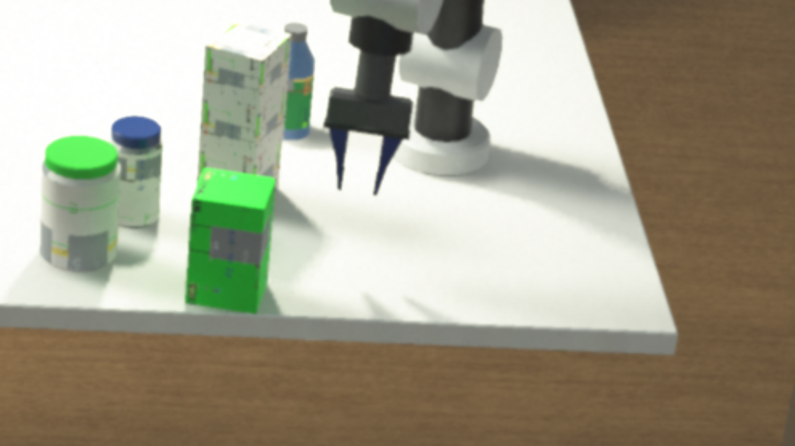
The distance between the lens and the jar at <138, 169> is 2.62m.
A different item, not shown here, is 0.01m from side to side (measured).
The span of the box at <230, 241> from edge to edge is 0.09m.
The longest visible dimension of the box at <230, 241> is 0.15m.
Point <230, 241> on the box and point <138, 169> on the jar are 0.19m apart.
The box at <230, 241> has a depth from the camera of 2.49m.
